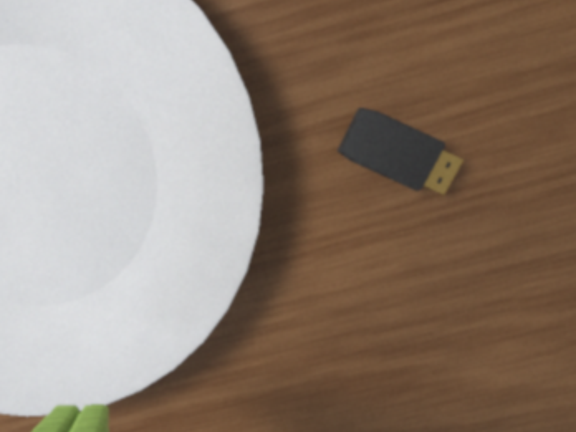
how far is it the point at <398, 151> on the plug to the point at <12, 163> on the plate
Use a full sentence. In the real scene, the point at <398, 151> on the plug and the point at <12, 163> on the plate are separated by 14.4 cm, point to point.
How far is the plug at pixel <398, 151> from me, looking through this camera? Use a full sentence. The distance from the camera to the plug at pixel <398, 151> is 18.4 cm.
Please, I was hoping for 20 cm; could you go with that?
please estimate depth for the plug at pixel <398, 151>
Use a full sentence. The plug at pixel <398, 151> has a depth from the camera of 18.4 cm.
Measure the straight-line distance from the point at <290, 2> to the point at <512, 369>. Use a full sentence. Measured in 3D, the distance from the point at <290, 2> to the point at <512, 369> is 16.9 cm.
